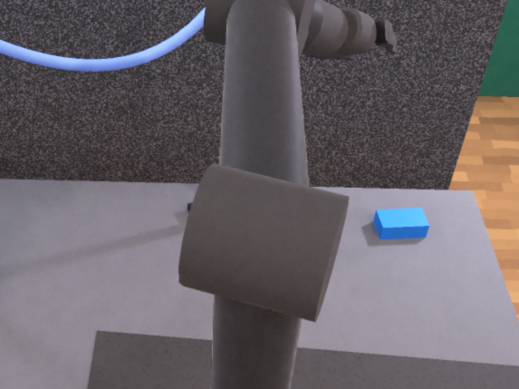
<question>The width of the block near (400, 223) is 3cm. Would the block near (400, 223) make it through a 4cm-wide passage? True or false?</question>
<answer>true</answer>
